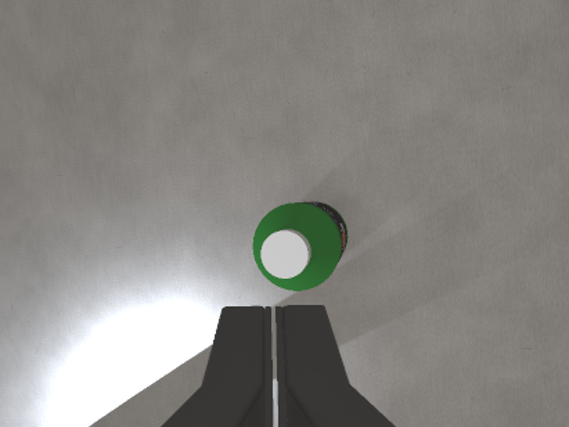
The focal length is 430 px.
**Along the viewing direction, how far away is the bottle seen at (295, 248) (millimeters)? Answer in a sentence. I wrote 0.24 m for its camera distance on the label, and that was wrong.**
Relative to the camera, the bottle seen at (295, 248) sits at a depth of 267 millimetres.

